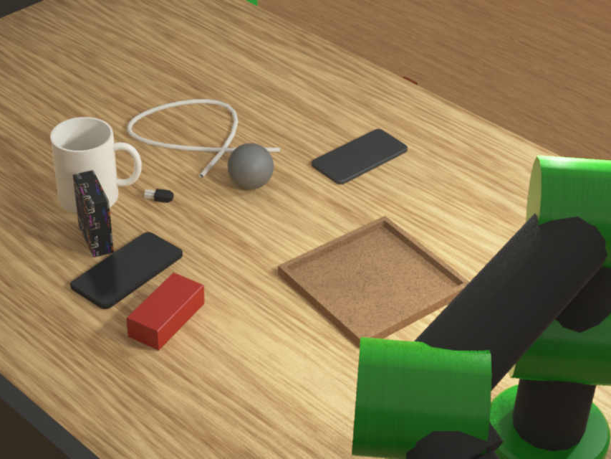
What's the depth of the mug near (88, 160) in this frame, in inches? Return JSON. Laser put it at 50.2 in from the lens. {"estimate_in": 50.2}
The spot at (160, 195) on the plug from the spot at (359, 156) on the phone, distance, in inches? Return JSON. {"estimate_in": 9.3}
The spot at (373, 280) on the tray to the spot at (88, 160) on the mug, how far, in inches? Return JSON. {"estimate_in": 12.7}
